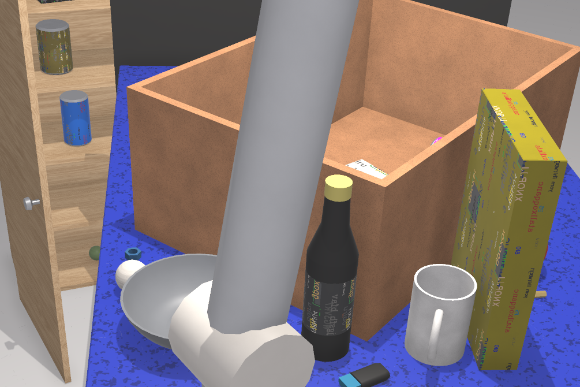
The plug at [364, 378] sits 1.042 meters from the camera.
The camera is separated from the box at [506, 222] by 0.983 meters.
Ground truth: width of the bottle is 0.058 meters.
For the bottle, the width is 0.058 meters.
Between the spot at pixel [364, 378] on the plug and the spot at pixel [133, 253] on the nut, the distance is 0.399 meters.
